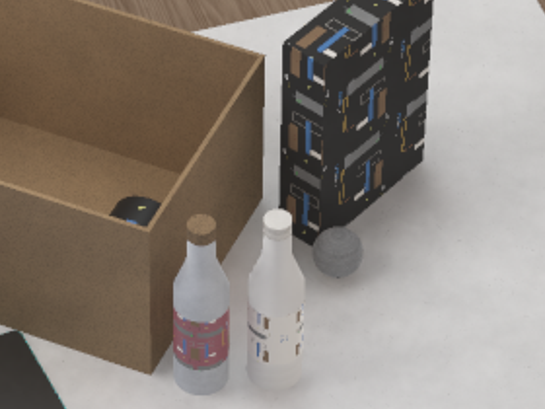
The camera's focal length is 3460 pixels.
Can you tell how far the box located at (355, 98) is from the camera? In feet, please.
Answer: 12.4
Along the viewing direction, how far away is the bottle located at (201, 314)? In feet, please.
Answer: 11.9
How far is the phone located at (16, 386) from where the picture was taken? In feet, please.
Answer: 12.2
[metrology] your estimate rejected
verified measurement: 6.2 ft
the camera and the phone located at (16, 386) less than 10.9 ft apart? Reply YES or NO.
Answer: YES
